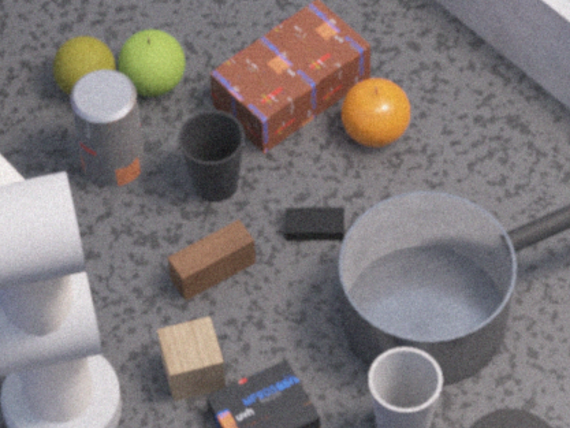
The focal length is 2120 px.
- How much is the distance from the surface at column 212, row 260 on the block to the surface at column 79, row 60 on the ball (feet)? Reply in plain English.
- In the real scene, the surface at column 212, row 260 on the block and the surface at column 79, row 60 on the ball are separated by 0.9 feet, point to point.
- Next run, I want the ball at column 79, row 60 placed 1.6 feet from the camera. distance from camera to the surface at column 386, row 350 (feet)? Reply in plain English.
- The z-distance from the camera to the surface at column 386, row 350 is 6.6 feet.
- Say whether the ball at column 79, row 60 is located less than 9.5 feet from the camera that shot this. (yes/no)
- yes
